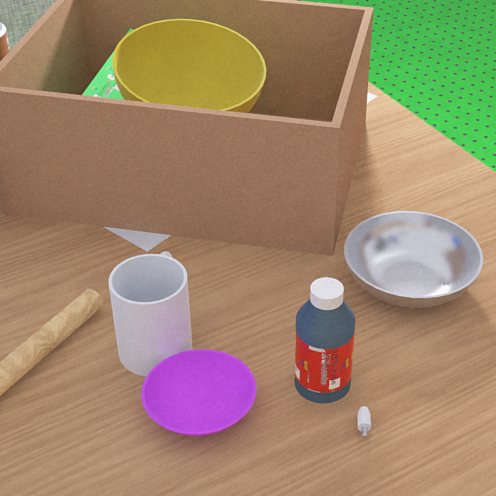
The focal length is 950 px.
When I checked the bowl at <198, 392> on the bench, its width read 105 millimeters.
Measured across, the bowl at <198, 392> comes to 105 millimeters.
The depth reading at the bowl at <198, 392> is 902 millimeters.
